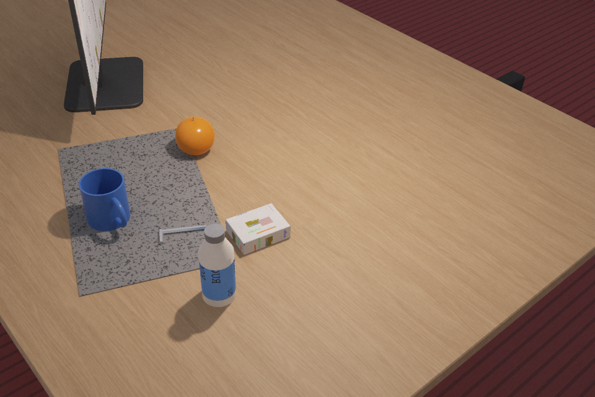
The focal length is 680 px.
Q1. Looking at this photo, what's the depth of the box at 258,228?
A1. 117 centimetres.

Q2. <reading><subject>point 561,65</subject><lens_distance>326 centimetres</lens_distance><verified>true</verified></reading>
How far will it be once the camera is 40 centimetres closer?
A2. 286 centimetres.

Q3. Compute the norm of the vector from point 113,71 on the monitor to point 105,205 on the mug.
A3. 55 centimetres.

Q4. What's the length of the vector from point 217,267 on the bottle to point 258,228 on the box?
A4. 17 centimetres.

